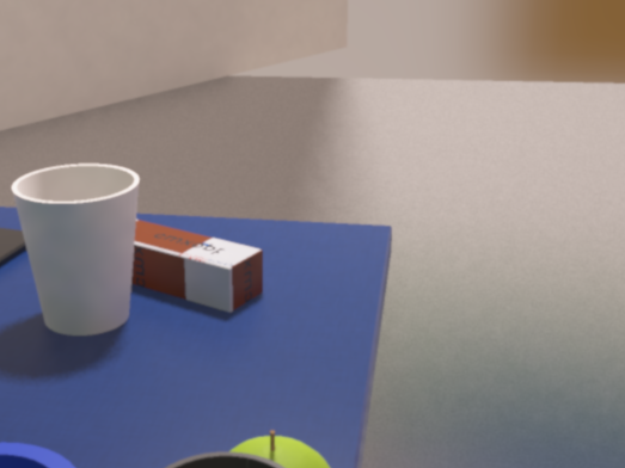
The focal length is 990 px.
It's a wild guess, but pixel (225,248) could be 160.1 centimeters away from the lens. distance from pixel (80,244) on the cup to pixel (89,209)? 2.7 centimeters
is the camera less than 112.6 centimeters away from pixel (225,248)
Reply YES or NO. YES
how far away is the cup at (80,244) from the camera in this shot 68.3 centimeters
